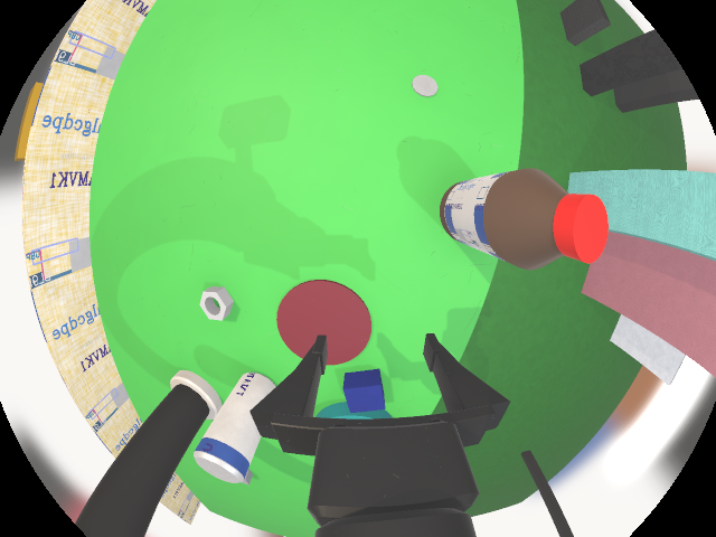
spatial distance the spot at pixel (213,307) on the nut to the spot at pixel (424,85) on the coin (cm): 31.5
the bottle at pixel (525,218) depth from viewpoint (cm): 9.3
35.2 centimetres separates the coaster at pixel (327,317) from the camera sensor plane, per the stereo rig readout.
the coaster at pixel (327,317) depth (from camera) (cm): 35.2
